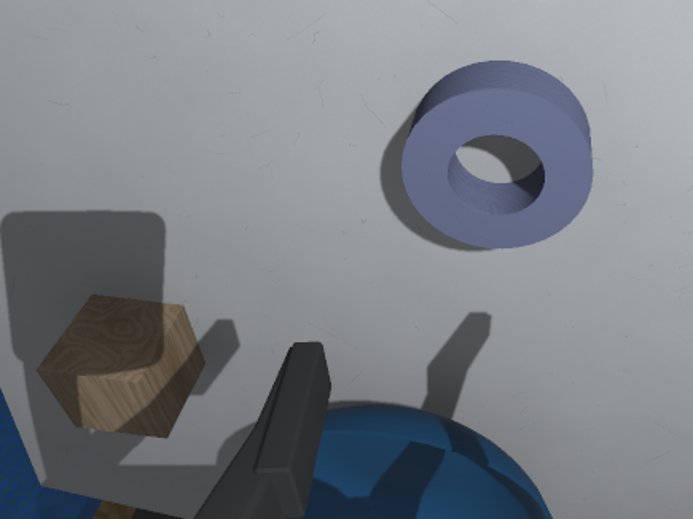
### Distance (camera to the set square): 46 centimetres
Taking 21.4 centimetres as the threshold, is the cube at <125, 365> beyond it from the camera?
yep

